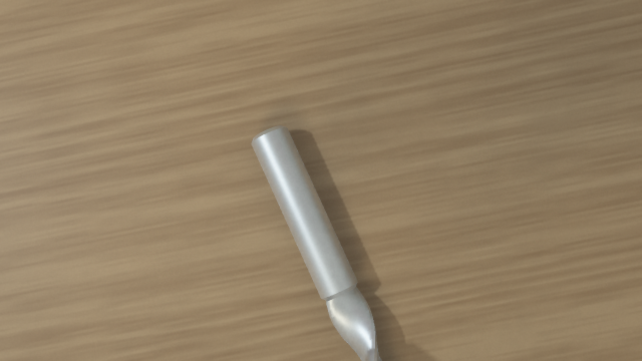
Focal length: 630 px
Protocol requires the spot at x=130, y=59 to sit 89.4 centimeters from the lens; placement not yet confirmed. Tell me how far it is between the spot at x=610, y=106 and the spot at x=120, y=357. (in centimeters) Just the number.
17.4
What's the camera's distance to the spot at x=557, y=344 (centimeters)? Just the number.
19.4
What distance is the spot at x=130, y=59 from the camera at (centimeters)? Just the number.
20.6
